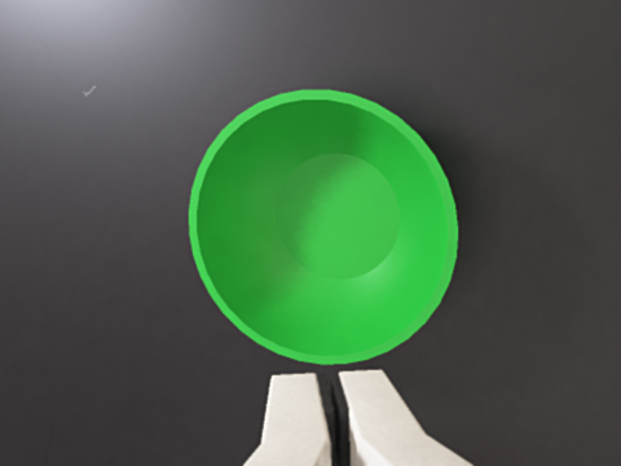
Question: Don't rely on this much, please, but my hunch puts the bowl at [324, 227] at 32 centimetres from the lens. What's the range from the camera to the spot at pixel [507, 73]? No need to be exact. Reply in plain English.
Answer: Relative to the camera, the spot at pixel [507, 73] sits at a depth of 21 centimetres.

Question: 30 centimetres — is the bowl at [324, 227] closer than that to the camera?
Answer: yep

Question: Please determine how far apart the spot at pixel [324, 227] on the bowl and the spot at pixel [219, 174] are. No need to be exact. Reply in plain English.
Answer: A string stretched from the spot at pixel [324, 227] on the bowl to the spot at pixel [219, 174] would measure 4 centimetres.

